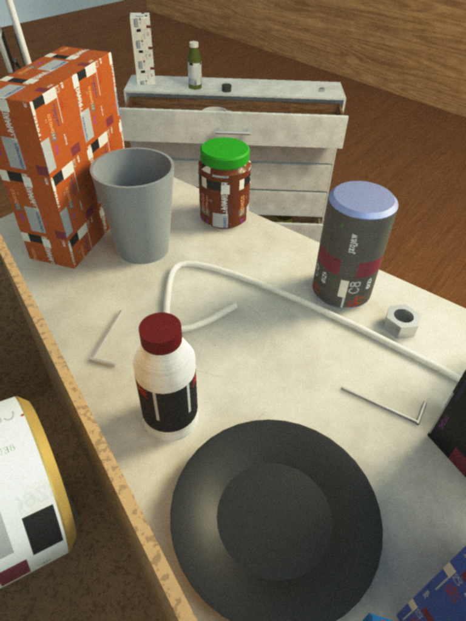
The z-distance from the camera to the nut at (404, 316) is 19.7 inches.
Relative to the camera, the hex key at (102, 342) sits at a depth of 18.5 inches.
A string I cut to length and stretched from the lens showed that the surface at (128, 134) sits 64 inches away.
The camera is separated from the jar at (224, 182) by 22.3 inches.
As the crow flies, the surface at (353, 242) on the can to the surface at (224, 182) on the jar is 7.5 inches.
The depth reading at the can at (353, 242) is 17.8 inches.
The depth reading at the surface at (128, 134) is 64 inches.
